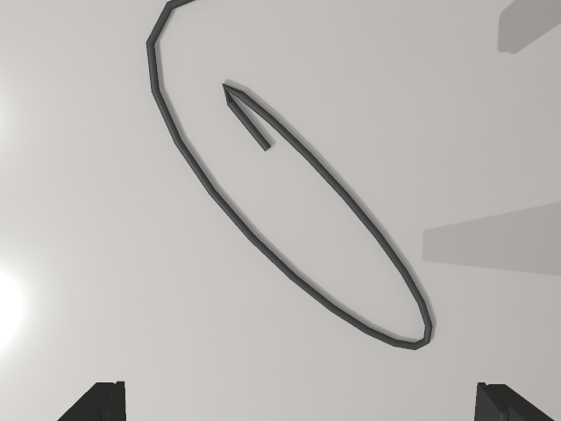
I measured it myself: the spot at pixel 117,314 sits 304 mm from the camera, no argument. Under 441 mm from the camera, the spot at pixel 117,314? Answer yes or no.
yes
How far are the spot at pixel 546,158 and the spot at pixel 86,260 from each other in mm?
258
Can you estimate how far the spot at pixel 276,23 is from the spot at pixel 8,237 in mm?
183
